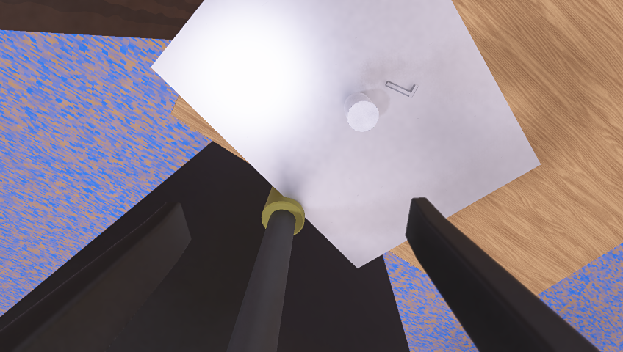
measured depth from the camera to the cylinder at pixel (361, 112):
38 centimeters
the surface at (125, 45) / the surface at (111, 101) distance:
30 centimeters
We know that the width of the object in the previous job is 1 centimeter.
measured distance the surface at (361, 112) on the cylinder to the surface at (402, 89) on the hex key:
10 centimeters
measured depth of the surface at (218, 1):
39 centimeters
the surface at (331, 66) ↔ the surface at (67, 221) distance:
210 centimeters
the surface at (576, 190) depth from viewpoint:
51 centimeters
